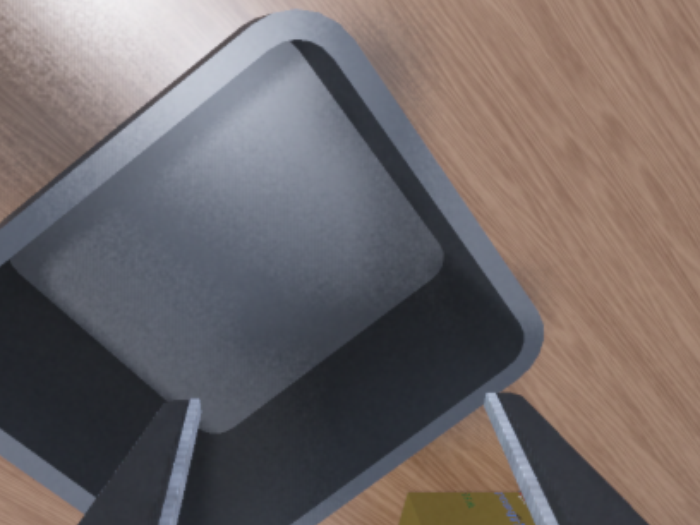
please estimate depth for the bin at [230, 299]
24.9 cm
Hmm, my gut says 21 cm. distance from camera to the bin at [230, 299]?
24.9 cm
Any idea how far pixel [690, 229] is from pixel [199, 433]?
28.2 cm
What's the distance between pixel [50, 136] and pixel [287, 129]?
9.8 cm
